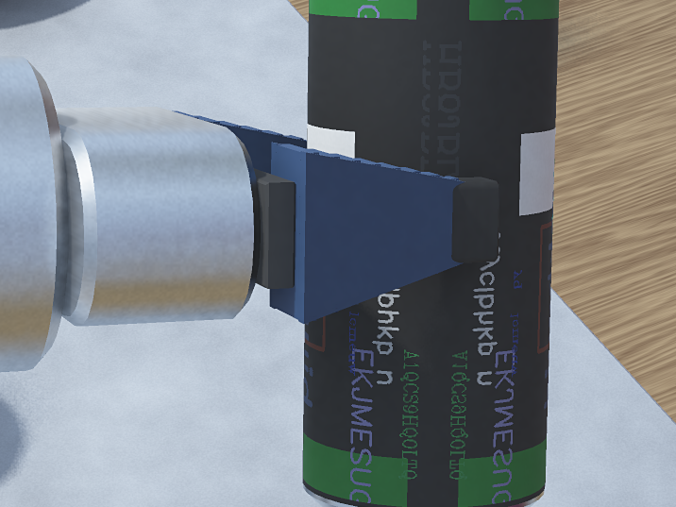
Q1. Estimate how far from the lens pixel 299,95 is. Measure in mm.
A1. 1012 millimeters

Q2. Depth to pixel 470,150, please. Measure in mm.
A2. 446 millimeters

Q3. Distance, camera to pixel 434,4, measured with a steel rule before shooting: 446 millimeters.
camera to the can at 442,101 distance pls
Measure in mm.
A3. 449 millimeters

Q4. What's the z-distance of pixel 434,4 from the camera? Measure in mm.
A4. 446 millimeters

